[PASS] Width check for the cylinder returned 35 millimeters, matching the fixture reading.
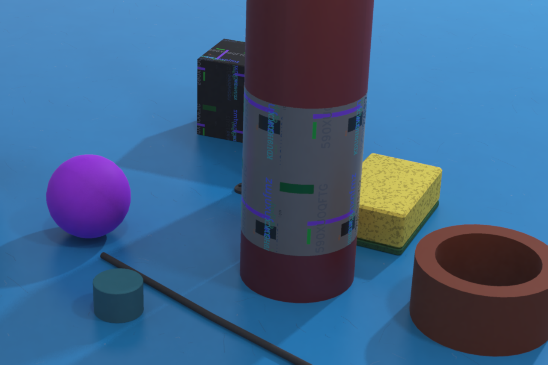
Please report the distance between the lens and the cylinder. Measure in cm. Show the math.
True size = 3.5 cm, as given
Endpoints: (93, 296), (143, 295)
Size in pixels = √((143 - 93)² + (296 - 295)²) = 50 px
Focal length ≈ 1200 px
Distance = focal length · true size / size in pixels = 1200 · 3.5 / 50 = 84.0 cm
